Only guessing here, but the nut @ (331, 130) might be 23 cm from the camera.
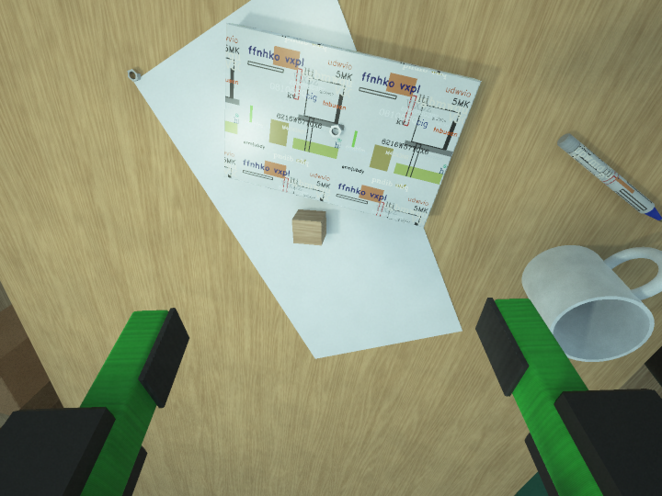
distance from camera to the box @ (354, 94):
27 cm
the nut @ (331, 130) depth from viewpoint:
29 cm
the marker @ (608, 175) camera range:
28 cm
